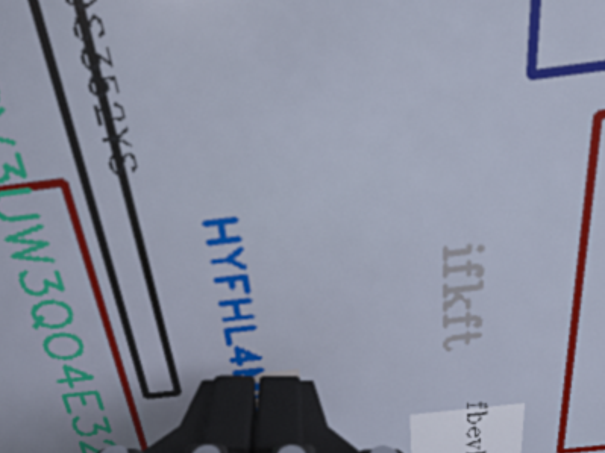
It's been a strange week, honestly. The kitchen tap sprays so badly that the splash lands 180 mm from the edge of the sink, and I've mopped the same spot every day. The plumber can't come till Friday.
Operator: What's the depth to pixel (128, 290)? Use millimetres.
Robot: It's about 102 mm away.
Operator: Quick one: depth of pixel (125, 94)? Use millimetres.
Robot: I'd estimate 89 mm.
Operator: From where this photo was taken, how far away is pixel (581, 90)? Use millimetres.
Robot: It's about 92 mm away.
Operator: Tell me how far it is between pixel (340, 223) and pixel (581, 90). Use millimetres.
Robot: approx 49 mm
